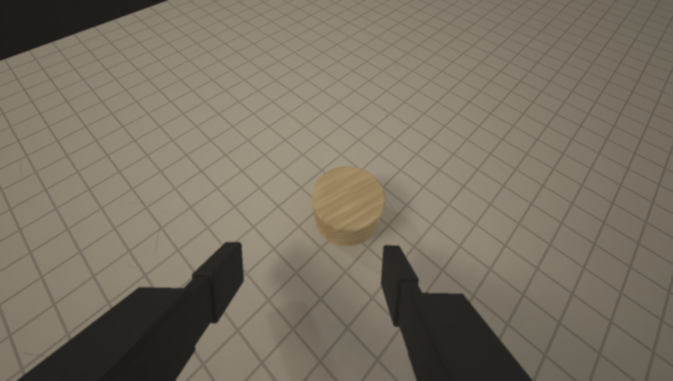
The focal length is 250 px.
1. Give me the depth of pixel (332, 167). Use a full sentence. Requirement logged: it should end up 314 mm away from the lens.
Along the camera's viewing axis, pixel (332, 167) is 178 mm out.
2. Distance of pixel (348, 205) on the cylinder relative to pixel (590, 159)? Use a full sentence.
The Euclidean distance from pixel (348, 205) on the cylinder to pixel (590, 159) measures 193 mm.
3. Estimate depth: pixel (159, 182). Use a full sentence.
The camera is separated from pixel (159, 182) by 169 mm.
